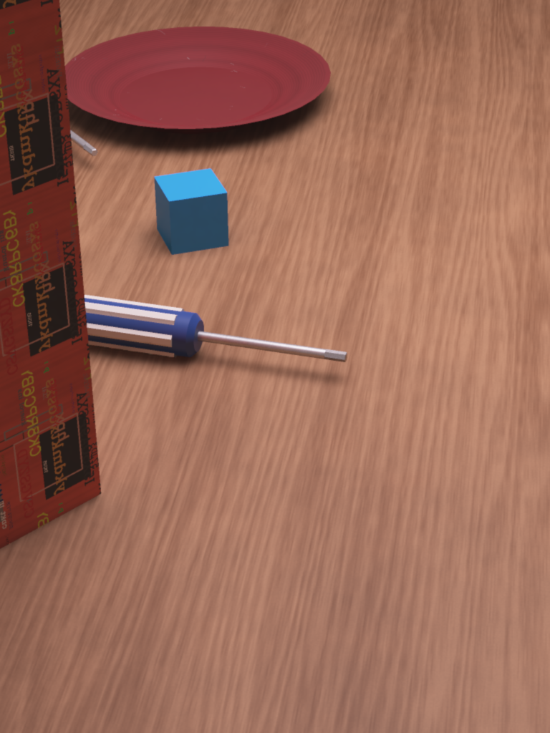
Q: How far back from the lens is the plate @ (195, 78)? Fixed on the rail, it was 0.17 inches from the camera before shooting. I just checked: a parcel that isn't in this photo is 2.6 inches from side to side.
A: It looks closer to 41.3 inches, so I'd double-check that 0.17 inches.
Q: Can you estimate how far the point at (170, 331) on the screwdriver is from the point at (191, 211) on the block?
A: 4.4 inches
